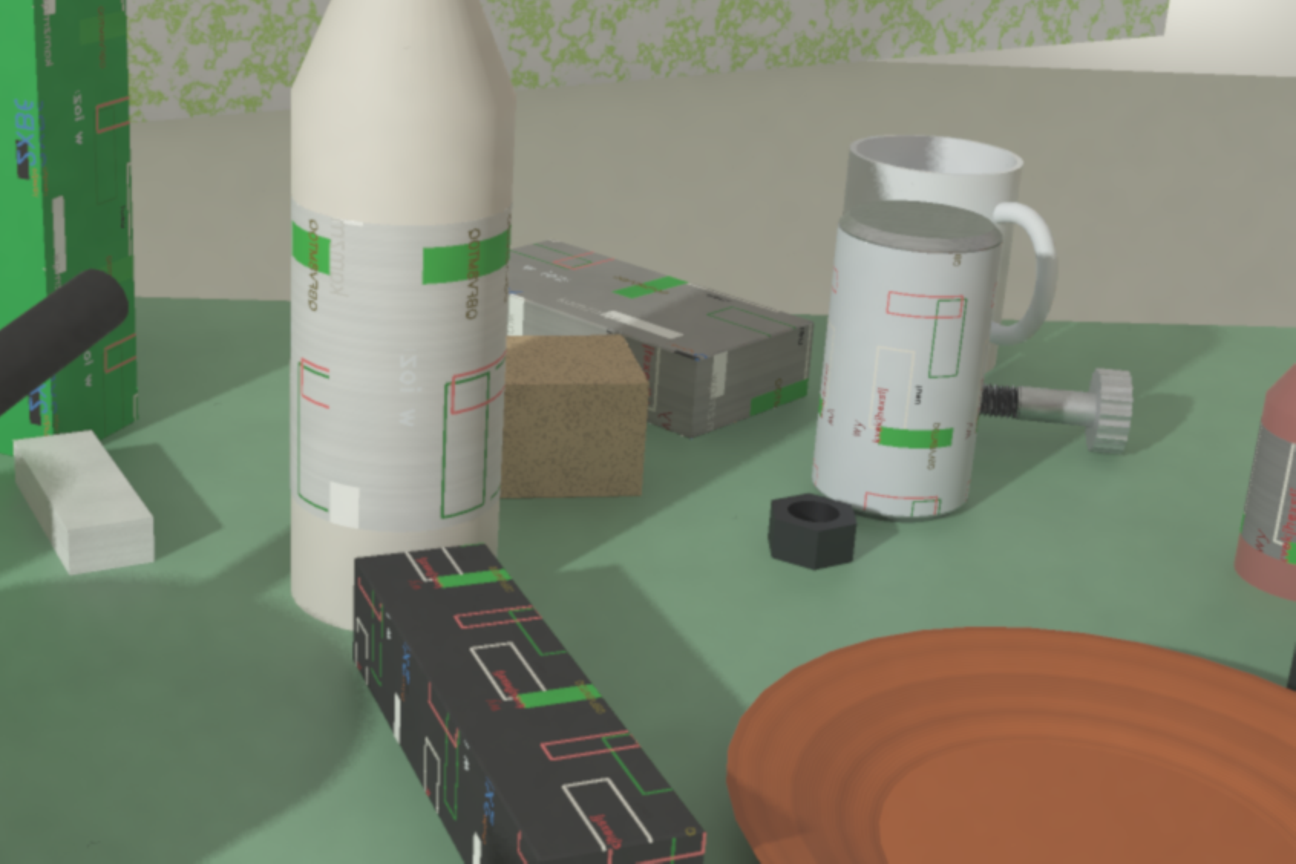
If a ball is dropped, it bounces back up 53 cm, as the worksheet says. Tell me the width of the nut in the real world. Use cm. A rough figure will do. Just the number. 3
